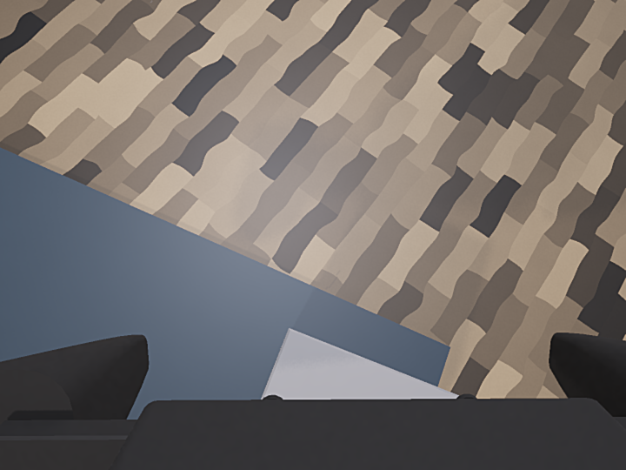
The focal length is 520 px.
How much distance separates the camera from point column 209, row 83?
Looks like 22.7 cm.
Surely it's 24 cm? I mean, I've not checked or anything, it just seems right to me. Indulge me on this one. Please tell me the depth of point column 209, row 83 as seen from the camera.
Estimated at 22.7 cm.
